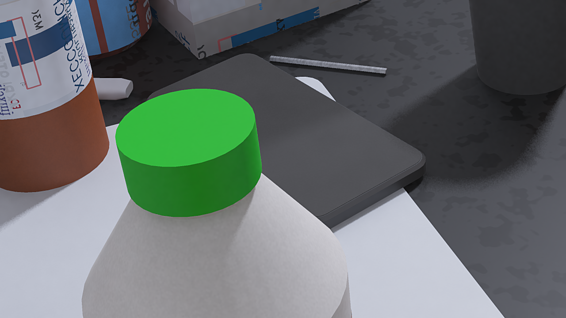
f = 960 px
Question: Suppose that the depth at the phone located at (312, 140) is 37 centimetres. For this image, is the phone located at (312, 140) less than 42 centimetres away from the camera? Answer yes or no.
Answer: Yes

